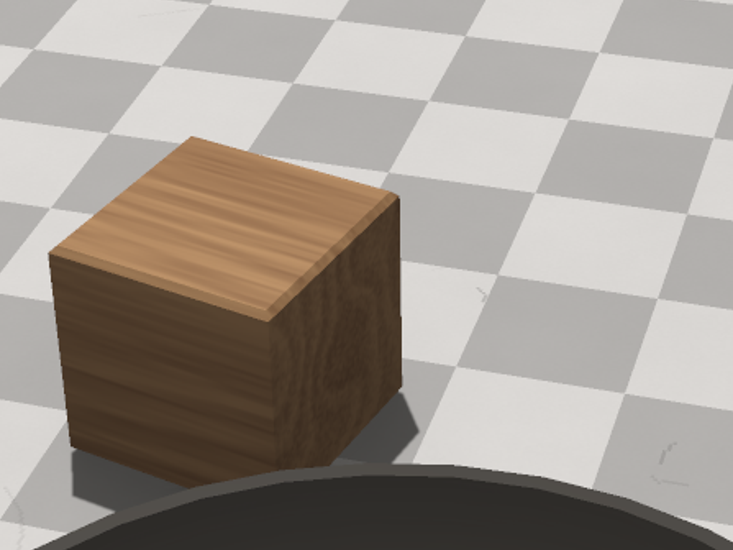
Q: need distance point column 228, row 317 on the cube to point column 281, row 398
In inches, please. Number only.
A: 0.7
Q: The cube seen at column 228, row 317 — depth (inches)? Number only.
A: 14.8
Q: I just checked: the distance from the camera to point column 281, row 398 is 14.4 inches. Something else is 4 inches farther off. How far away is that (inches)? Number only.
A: 18.4
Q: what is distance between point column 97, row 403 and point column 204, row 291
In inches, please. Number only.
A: 1.5
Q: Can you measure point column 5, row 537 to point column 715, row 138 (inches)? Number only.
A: 7.2
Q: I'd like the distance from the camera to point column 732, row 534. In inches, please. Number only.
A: 14.7
